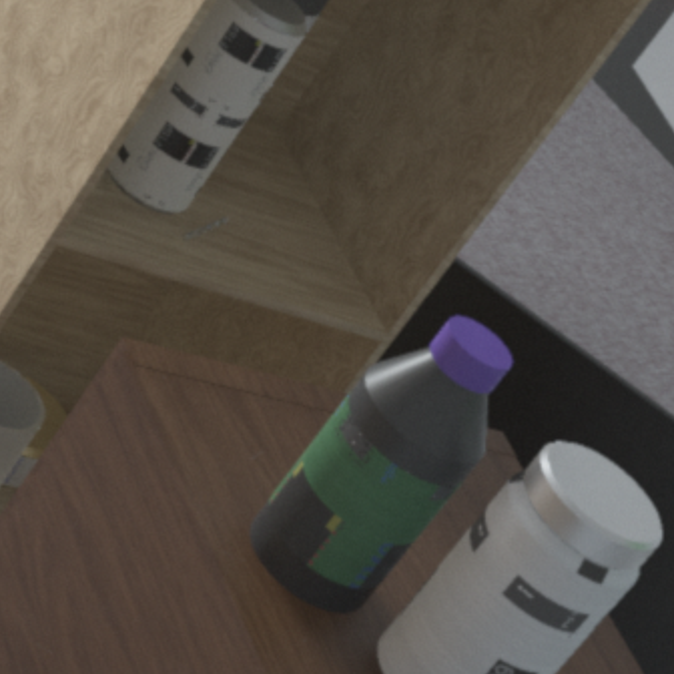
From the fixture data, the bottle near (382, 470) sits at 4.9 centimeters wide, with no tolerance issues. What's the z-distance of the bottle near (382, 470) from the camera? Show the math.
Physical size: about 4.9 cm (your figure)
Opposite edges: (333, 416), (444, 505)
Apparent size = sqrt((444 - 333)^2 + (505 - 416)^2) = 142 px
Focal length: about 2250 px
Depth = focal length * physical size / apparent size = 2250 * 4.9 / 142 = 77.6 cm
